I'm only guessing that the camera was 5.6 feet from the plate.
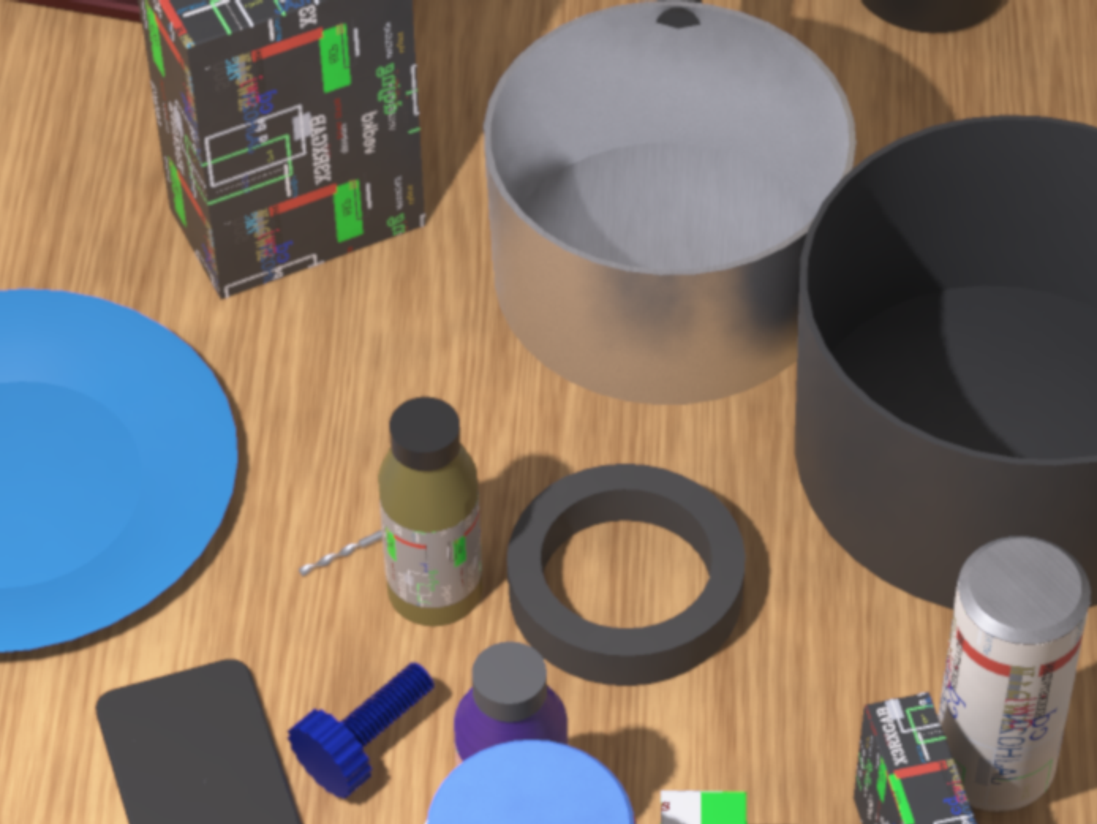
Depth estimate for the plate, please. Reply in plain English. Maybe 5.1 feet.
